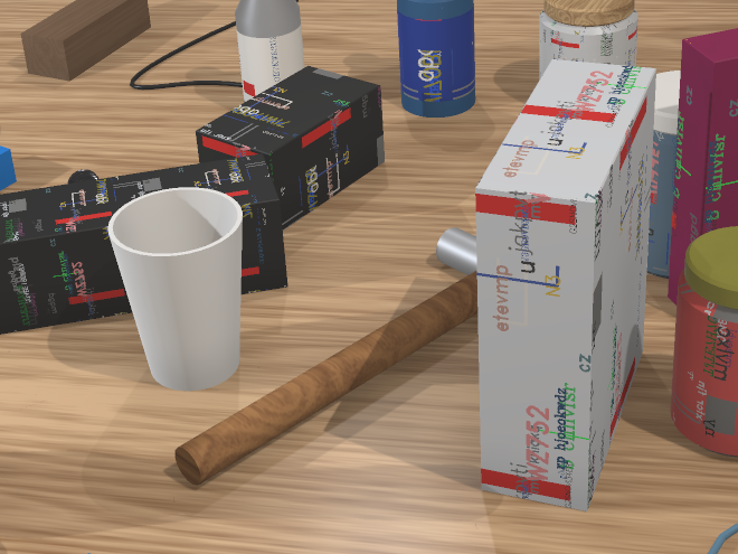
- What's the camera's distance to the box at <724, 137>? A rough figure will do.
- 90 cm
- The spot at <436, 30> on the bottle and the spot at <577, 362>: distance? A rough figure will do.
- 49 cm
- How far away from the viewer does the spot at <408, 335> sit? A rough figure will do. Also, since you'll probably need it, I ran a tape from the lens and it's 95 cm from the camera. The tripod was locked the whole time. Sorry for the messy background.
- 95 cm
